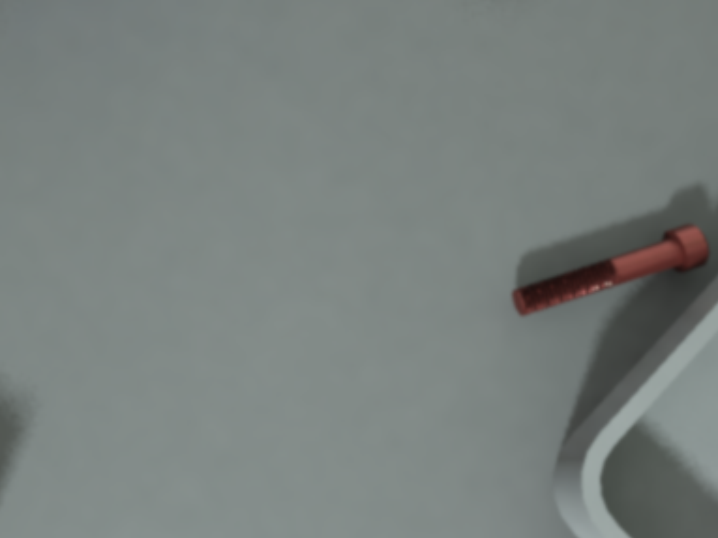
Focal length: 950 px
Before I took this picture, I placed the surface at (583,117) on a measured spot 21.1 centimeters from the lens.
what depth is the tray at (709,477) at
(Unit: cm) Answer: 19.4 centimeters
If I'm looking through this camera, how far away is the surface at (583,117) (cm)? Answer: 21.1 centimeters
